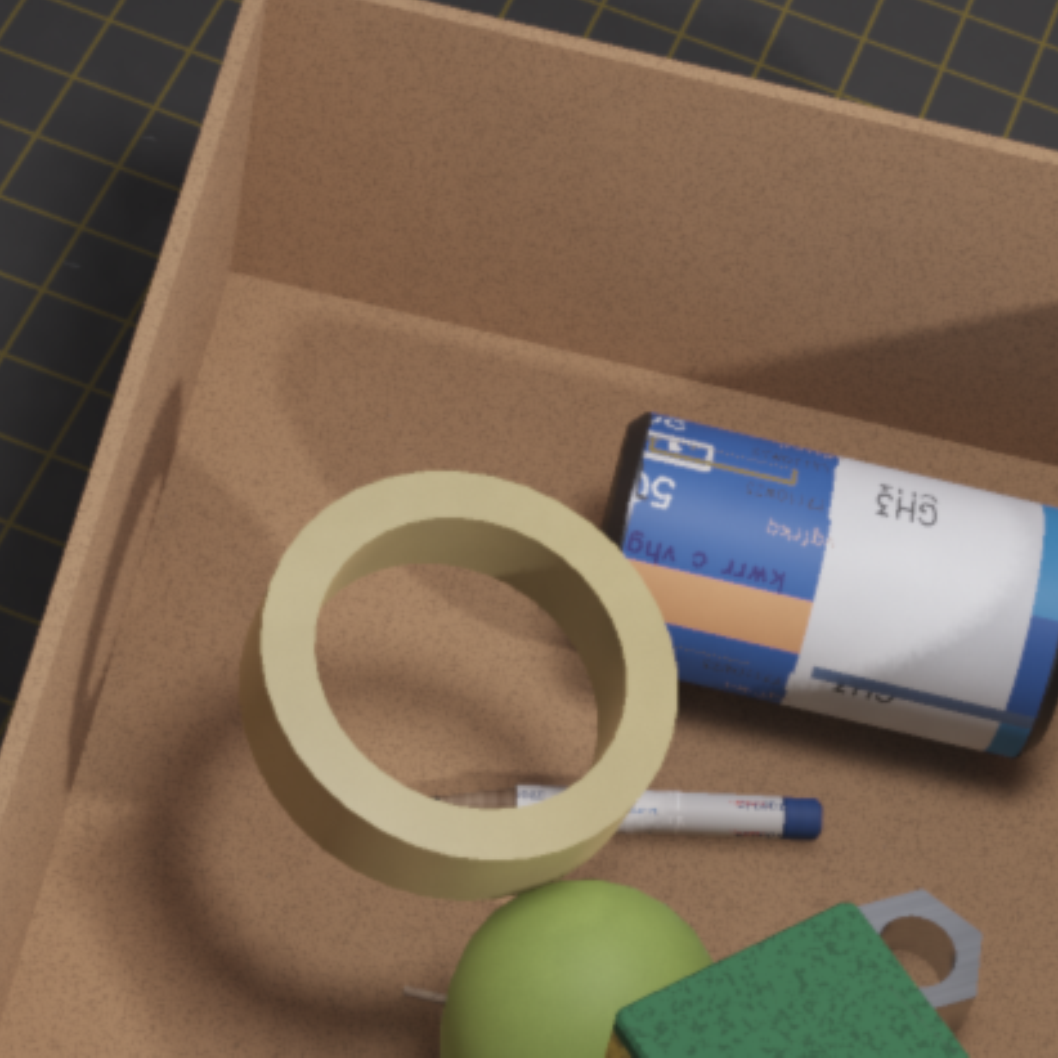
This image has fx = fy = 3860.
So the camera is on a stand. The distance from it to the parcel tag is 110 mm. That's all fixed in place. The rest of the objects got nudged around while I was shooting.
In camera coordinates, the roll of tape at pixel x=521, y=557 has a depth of 934 mm.
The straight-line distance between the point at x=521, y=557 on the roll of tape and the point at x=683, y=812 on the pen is 91 mm.
